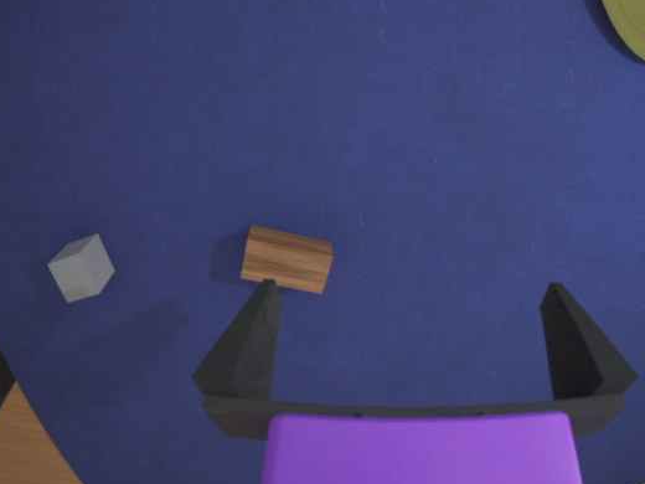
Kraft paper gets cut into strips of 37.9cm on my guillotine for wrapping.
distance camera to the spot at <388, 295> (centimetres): 31.6
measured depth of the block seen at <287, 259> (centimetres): 27
